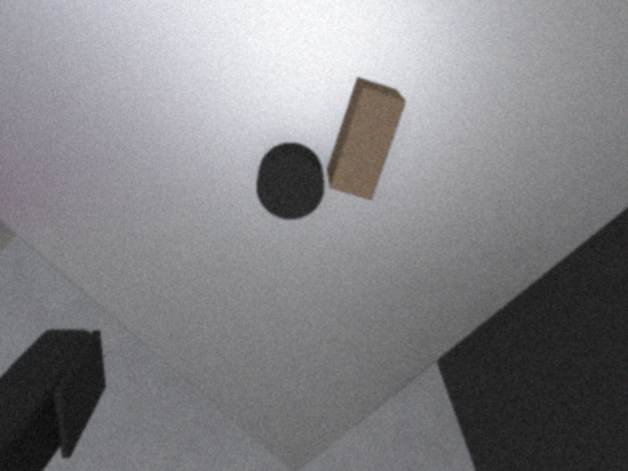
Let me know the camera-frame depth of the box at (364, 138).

0.408 m from the camera.

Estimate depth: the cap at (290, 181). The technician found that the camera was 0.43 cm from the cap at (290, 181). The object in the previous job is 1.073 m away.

Roughly 0.43 m. The 0.43 cm figure must have the wrong number or unit.

